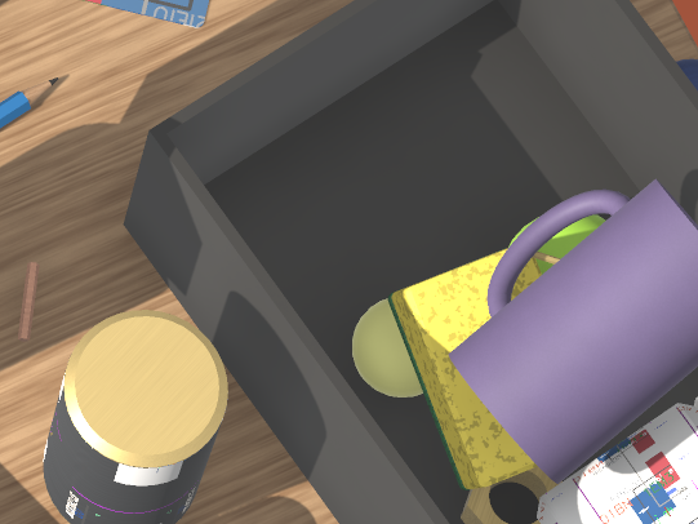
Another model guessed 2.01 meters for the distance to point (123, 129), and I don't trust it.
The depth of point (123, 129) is 2.43 meters.
